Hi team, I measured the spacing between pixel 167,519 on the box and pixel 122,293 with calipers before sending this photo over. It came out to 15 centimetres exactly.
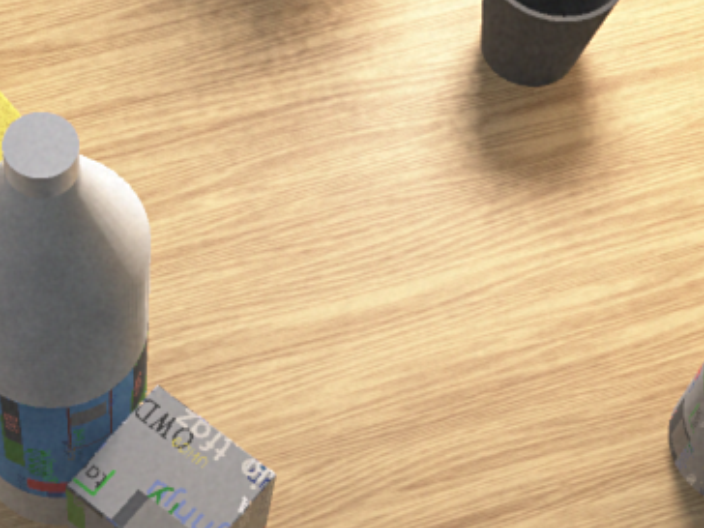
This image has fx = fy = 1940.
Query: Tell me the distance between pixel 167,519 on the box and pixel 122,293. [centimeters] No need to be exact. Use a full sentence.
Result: The vector from pixel 167,519 on the box to pixel 122,293 has a length of 15 centimetres.
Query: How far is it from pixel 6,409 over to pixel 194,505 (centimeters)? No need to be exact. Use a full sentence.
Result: The straight-line distance between pixel 6,409 and pixel 194,505 is 11 centimetres.
